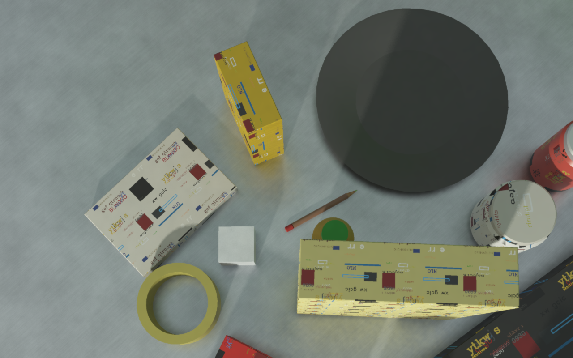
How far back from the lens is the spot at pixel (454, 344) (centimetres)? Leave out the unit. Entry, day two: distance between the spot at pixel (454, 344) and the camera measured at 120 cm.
120

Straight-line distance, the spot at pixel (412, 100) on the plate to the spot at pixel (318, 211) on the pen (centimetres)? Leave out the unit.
24.6

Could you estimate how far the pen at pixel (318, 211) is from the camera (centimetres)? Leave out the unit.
126.8

